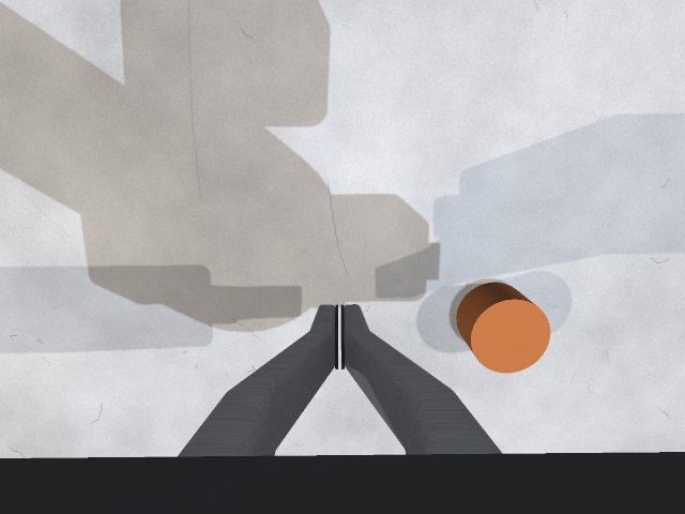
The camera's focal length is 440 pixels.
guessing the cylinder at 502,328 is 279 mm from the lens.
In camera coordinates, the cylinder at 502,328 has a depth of 168 mm.
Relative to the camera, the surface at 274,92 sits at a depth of 165 mm.
